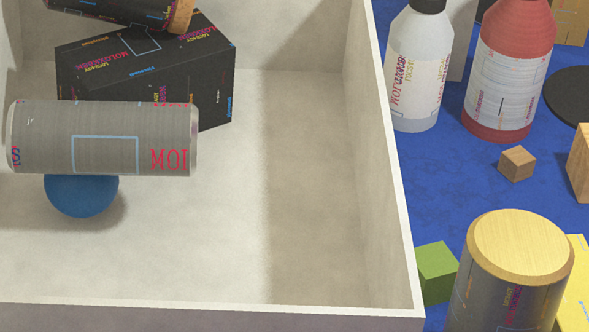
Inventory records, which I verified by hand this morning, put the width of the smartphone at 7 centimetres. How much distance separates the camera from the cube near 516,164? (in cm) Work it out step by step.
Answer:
Real size ≈ 3.1 cm
Endpoints: (502, 151), (530, 176)
Size in the image = √((530 - 502)² + (176 - 151)²) = 38 px
Focal length ≈ 1130 px
Distance = focal length × real size / size in the image = 1130 × 3.1 / 38 = 92.2 cm
